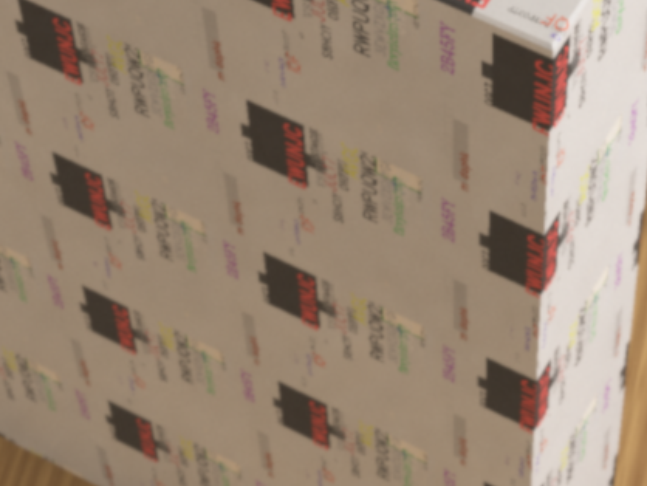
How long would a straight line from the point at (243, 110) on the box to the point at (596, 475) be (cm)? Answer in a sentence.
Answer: My estimate is 18.4 cm.
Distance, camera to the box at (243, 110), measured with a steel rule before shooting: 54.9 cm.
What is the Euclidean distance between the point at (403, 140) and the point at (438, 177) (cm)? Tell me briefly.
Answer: 1.1 cm
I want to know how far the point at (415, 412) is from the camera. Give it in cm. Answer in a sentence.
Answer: That's 61.5 cm.
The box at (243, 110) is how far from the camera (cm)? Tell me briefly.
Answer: 54.9 cm, as you mentioned.
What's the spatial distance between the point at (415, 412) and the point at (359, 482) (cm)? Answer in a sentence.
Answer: It comes to 5.4 cm.
